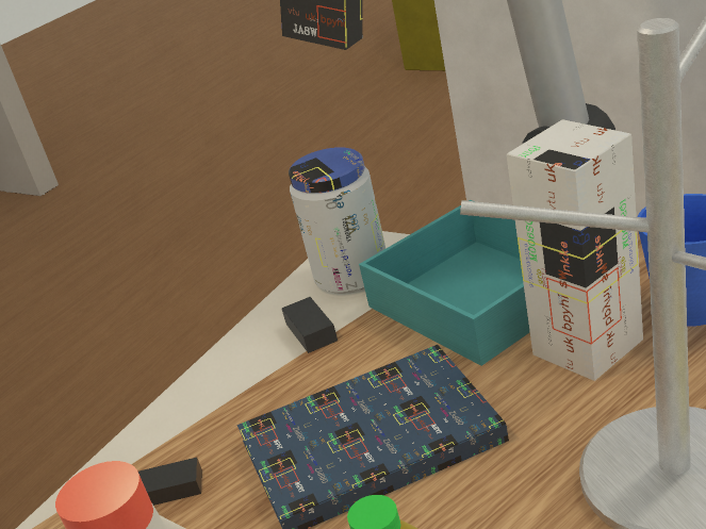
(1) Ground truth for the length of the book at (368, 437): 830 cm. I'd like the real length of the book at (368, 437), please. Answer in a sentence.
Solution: 830 cm can't be right. It looks like about 19.4 cm.
